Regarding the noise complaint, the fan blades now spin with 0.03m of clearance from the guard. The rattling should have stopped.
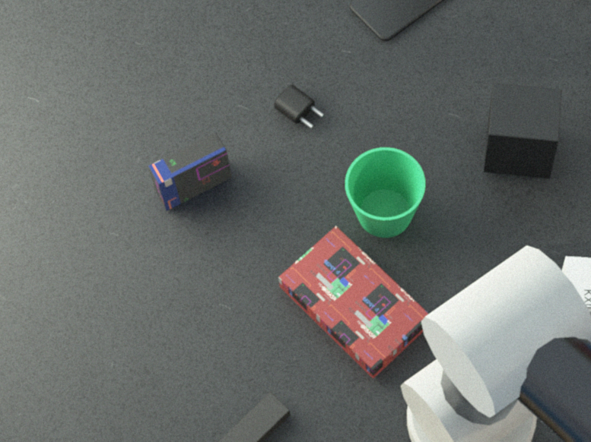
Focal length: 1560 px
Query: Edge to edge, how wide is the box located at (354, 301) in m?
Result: 0.09m, roughly.
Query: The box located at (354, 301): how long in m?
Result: 0.15m.
